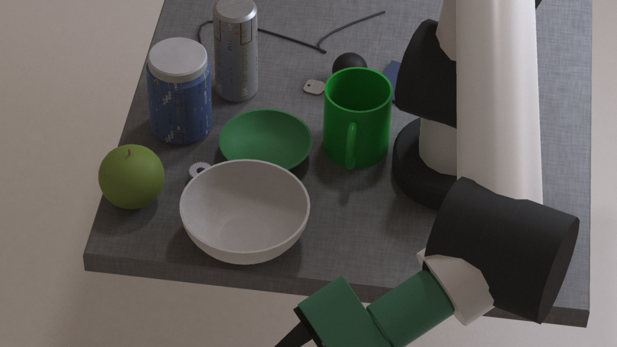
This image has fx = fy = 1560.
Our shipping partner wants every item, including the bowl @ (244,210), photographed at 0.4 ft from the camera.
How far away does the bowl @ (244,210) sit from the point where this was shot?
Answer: 5.9 ft
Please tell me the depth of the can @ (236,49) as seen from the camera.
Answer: 6.2 ft
